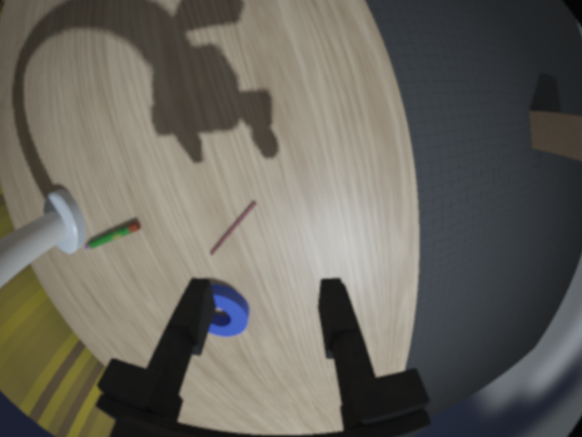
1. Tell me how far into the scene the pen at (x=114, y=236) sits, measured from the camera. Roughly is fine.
20 cm.
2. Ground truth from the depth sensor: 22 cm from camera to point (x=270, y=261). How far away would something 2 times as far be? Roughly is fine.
44 cm.
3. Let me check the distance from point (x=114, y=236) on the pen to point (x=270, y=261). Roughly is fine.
18 cm.
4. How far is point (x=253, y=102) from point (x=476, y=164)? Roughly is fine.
117 cm.
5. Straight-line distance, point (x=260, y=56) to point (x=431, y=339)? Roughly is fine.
184 cm.
